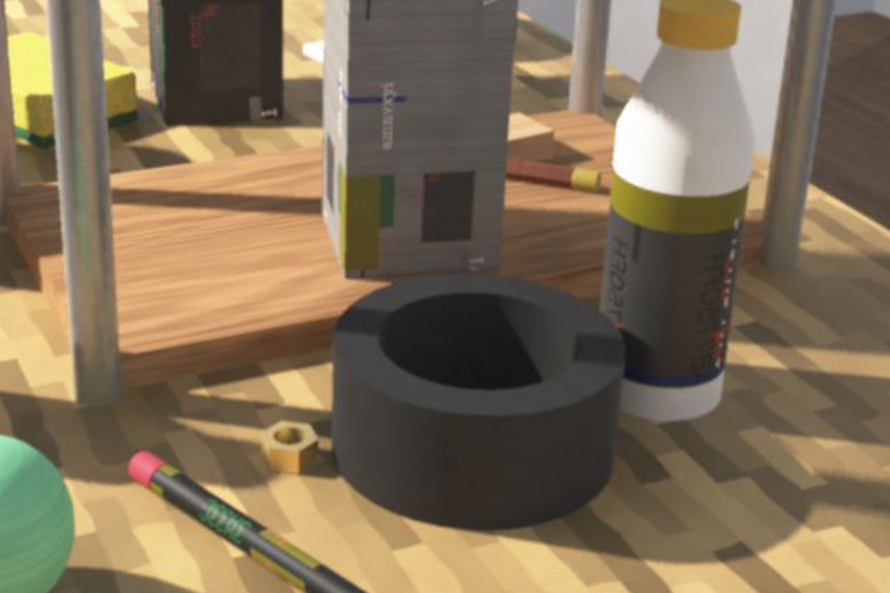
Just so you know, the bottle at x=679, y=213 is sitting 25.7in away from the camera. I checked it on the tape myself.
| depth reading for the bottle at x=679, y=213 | 25.7in |
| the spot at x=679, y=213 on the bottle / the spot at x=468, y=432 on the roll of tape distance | 5.4in |
